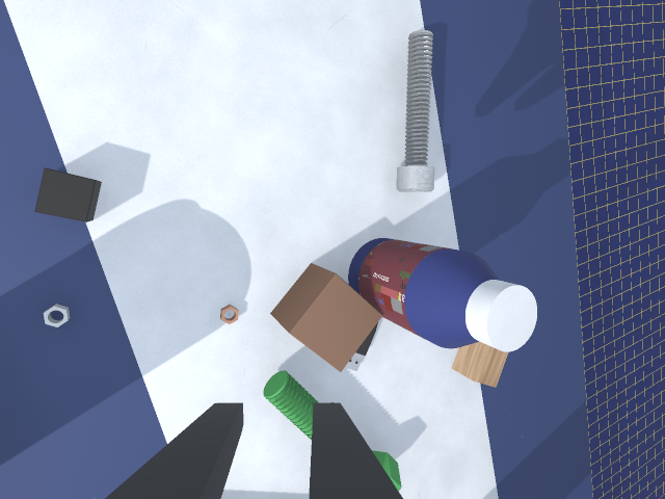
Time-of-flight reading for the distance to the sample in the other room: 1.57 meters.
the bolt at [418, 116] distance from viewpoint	0.25 meters
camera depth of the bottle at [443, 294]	0.18 meters
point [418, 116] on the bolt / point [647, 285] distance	1.69 meters
